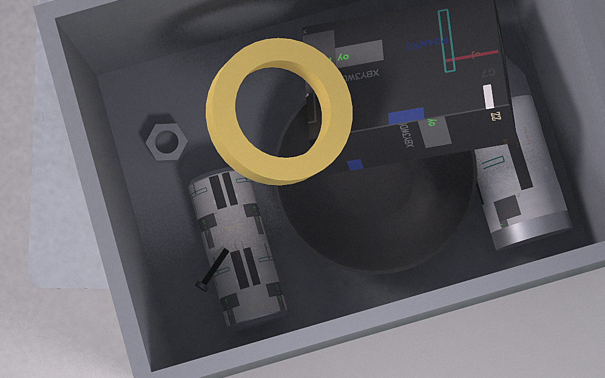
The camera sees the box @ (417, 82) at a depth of 123 cm.
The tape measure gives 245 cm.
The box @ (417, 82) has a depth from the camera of 245 cm.
